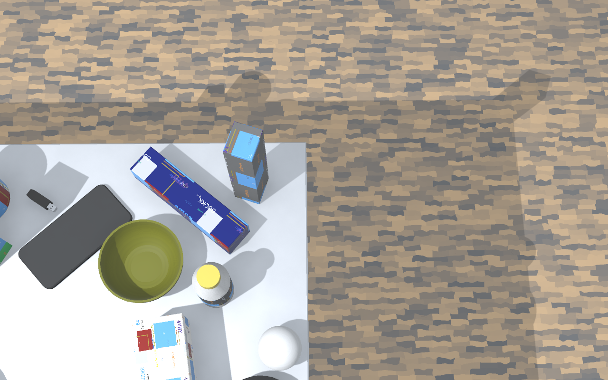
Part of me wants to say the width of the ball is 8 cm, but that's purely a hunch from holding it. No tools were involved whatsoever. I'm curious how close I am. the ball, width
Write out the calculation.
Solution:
Depth ≈ 100.9 cm
Edge pixels: (258, 348), (301, 348)
Size in the image = 301 - 258 = 43 px
Focal length ≈ 770 px
True size = depth · size in the image / focal length = 100.9 · 43 / 770 = 5.6 cm
